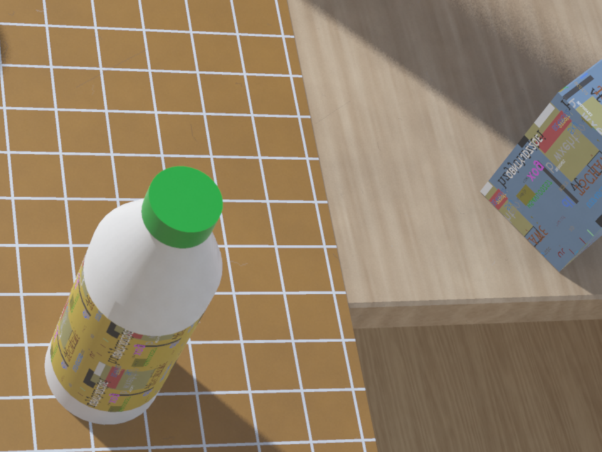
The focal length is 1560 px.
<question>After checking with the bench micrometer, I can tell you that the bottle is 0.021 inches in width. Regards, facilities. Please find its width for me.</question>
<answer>That 0.021 inches doesn't fit this picture. I'd estimate 2.1 inches.</answer>
